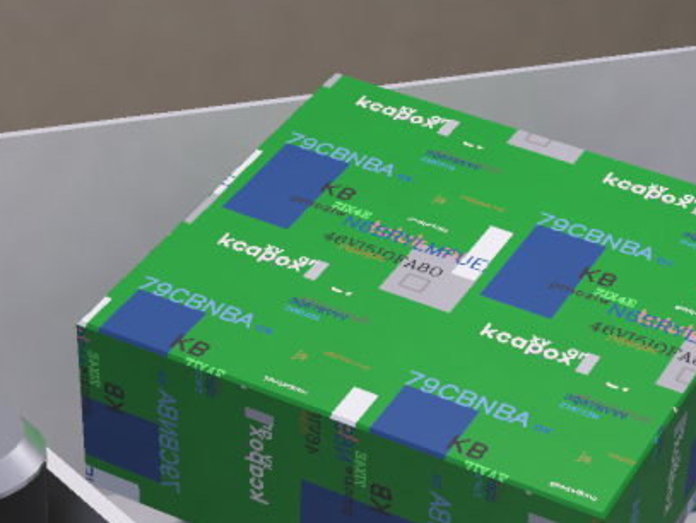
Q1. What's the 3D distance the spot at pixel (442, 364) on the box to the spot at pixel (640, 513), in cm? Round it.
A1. 5

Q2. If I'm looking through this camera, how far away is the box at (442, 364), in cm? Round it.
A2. 53

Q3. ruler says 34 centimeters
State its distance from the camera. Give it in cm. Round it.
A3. 34

